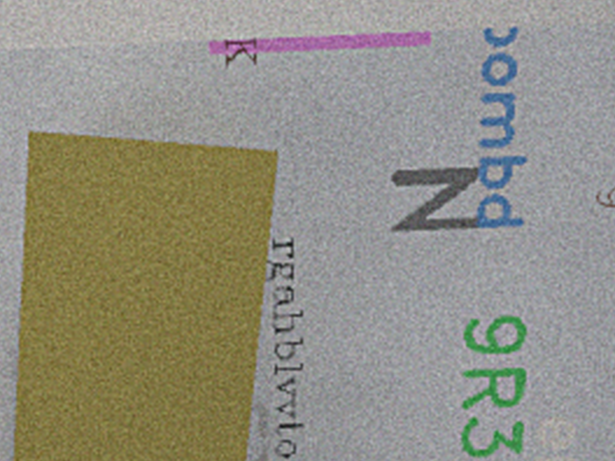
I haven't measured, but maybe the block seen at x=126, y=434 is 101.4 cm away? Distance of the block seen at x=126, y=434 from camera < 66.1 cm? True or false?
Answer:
true
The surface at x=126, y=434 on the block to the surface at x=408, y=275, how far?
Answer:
The direct distance between the surface at x=126, y=434 on the block and the surface at x=408, y=275 works out to 10.2 cm.
